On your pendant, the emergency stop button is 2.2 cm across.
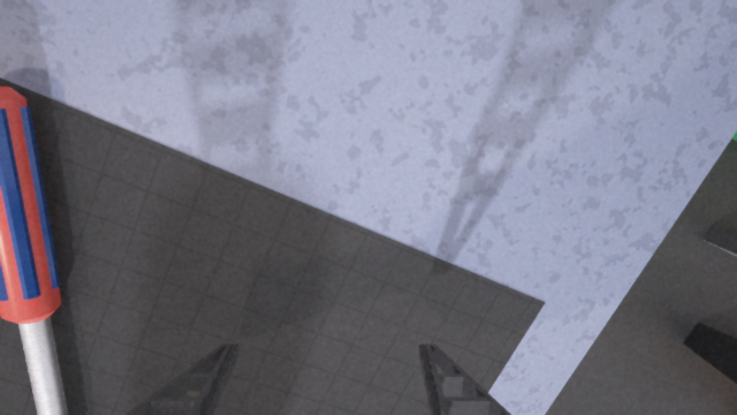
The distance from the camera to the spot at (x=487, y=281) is 16.6 cm.
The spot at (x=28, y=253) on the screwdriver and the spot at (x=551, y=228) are 17.1 cm apart.
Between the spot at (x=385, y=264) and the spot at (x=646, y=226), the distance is 10.1 cm.
